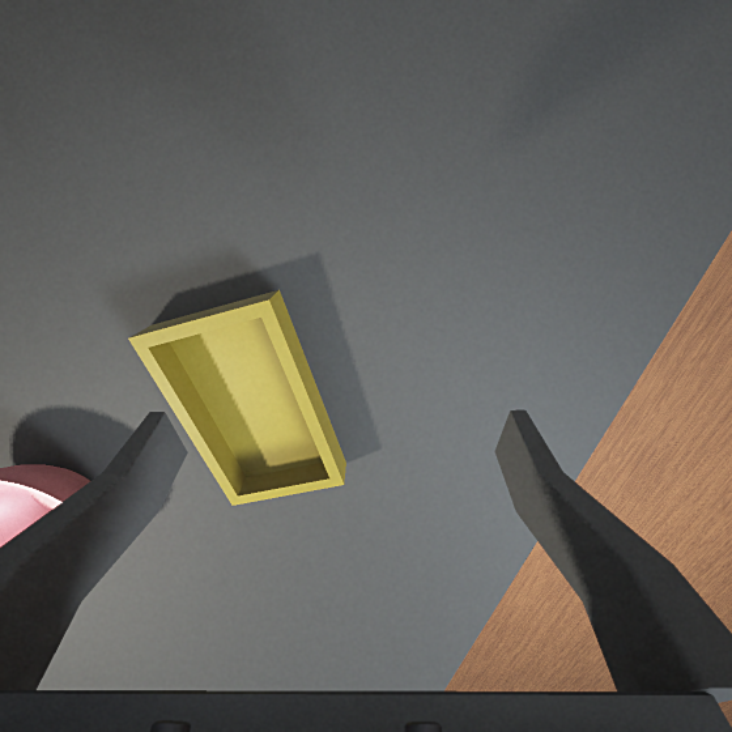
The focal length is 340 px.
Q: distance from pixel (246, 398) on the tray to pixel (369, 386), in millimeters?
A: 78mm
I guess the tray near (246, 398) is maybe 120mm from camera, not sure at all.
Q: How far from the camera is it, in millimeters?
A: 216mm
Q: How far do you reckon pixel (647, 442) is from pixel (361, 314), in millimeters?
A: 1592mm
